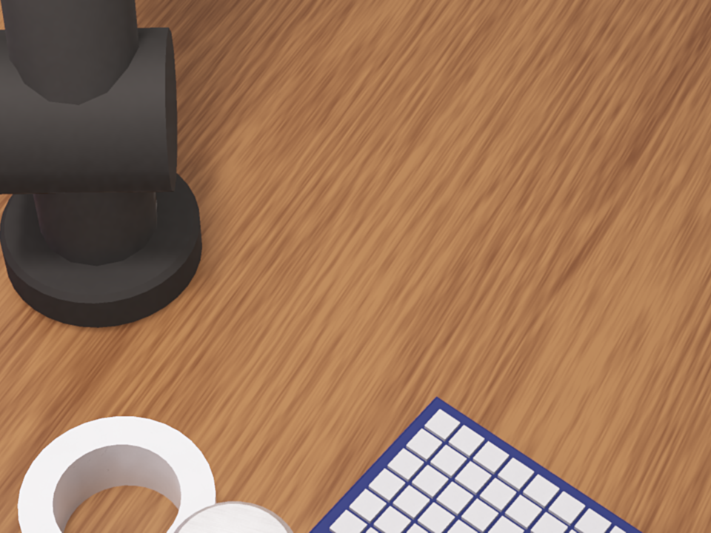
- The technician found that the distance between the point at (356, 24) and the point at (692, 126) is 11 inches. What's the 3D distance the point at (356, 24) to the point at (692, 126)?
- 11 inches.
